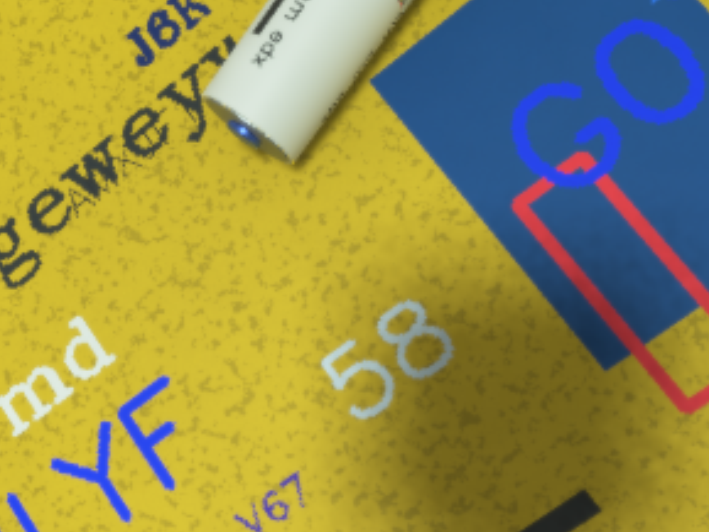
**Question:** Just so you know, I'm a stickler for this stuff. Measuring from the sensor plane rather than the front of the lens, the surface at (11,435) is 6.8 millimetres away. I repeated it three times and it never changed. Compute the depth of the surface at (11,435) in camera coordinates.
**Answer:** That 6.8 millimetres doesn't fit this picture. I'd estimate 178 millimetres.

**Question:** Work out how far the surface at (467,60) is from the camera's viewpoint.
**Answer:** 181 millimetres

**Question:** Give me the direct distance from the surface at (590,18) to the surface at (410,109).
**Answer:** 29 millimetres

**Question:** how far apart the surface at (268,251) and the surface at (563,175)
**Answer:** 47 millimetres

